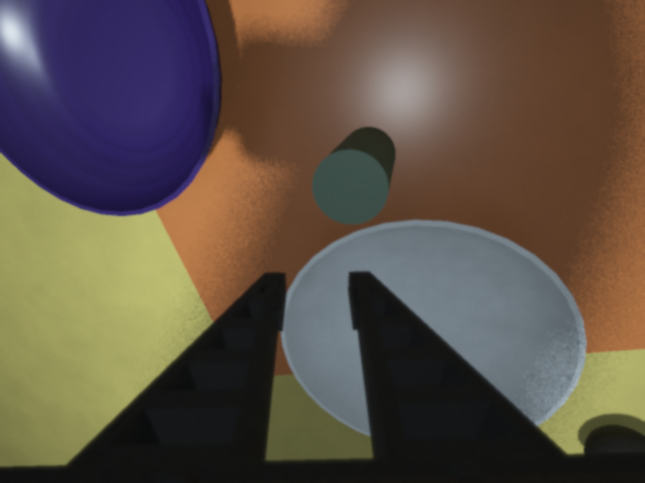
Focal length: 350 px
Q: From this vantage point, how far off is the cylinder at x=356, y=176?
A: about 0.14 metres
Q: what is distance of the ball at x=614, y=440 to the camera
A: about 0.222 metres
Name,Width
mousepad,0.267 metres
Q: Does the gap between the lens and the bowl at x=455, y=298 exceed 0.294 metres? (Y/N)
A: N
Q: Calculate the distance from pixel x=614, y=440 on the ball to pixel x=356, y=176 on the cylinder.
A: about 0.244 metres
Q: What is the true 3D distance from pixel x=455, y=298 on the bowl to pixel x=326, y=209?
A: about 0.123 metres
